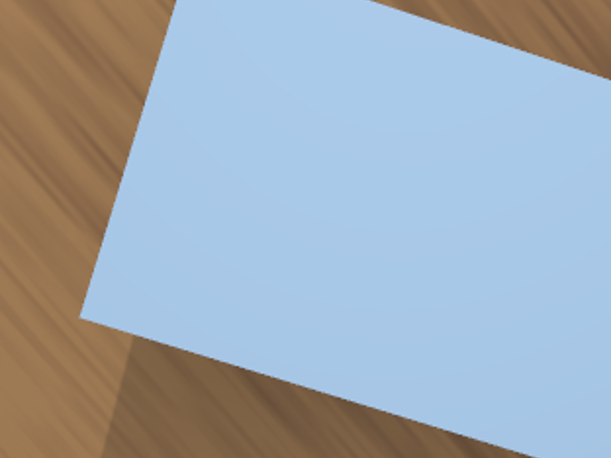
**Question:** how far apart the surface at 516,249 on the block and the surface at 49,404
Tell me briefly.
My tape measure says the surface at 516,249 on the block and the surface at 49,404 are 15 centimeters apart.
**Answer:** Straight line: 15 centimeters.

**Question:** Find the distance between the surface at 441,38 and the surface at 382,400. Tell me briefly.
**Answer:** I get 8 centimeters.

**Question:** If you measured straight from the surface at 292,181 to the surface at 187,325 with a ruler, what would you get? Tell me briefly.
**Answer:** 4 centimeters

